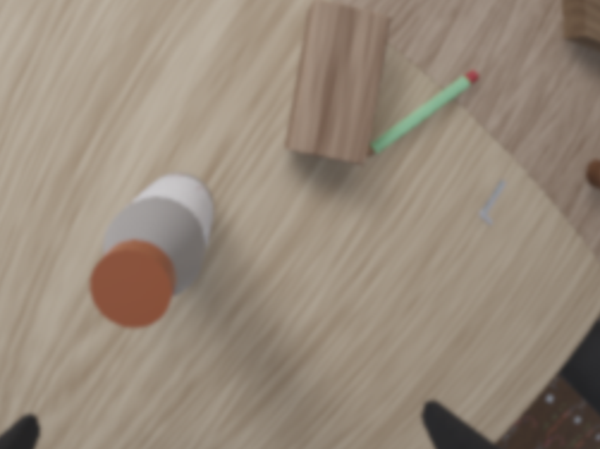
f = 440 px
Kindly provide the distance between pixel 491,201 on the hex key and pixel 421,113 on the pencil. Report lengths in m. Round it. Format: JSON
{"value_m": 0.09}
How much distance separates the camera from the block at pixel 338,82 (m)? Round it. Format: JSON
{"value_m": 0.24}
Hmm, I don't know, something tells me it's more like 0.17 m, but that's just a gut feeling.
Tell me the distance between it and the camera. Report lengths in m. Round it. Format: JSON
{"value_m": 0.24}
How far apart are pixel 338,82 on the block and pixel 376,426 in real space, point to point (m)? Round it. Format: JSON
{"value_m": 0.28}
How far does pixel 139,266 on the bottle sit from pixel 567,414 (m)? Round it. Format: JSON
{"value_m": 1.66}
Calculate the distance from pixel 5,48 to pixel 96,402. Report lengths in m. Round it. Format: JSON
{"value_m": 0.28}
